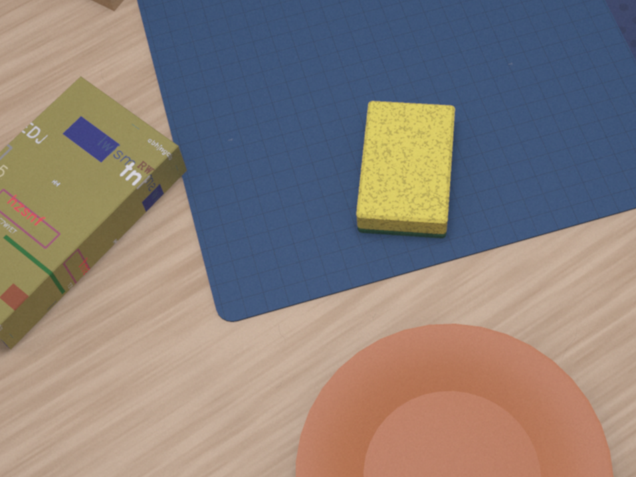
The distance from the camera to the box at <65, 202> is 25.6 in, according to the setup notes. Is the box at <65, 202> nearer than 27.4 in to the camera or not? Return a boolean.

true

